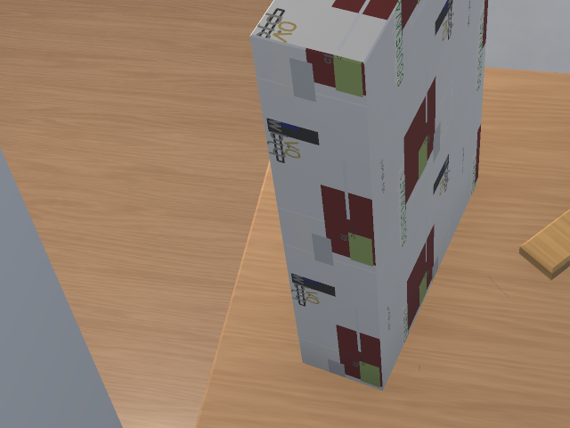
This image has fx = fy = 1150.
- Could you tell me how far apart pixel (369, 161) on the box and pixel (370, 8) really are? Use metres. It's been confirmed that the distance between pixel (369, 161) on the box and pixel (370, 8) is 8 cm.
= 0.08
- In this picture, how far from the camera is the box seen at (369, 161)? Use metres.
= 0.592
